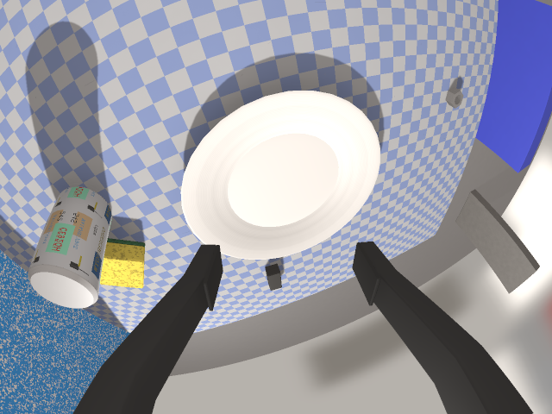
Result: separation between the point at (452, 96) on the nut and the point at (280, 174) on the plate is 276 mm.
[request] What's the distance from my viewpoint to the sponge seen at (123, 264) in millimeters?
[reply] approximately 265 millimetres
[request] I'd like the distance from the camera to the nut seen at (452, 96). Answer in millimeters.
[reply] approximately 258 millimetres
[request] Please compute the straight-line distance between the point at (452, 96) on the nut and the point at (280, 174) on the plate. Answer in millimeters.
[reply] 276 millimetres
